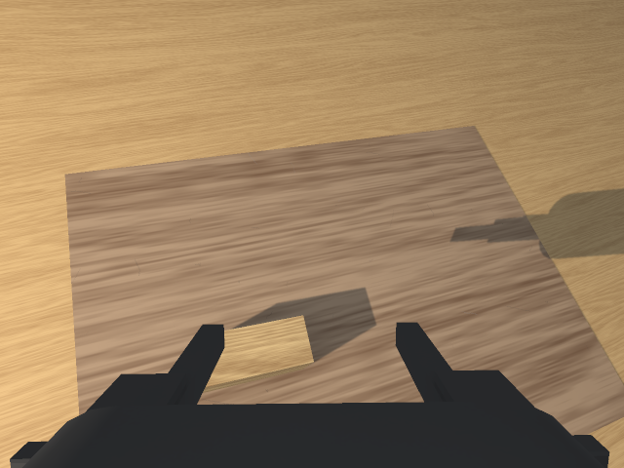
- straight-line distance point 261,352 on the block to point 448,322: 17.1 cm
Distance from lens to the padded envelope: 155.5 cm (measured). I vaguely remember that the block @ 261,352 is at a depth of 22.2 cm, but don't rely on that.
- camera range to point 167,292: 28.8 cm
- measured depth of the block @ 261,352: 24.3 cm
